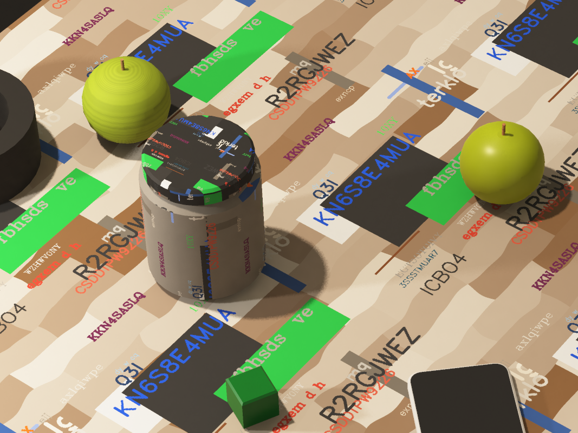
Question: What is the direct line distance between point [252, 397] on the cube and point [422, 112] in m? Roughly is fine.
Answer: 0.3

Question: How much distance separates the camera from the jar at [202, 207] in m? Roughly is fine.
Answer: 1.6

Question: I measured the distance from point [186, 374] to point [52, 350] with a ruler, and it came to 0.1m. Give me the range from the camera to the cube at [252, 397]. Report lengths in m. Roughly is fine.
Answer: 1.6

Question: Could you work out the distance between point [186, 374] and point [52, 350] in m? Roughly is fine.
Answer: 0.1

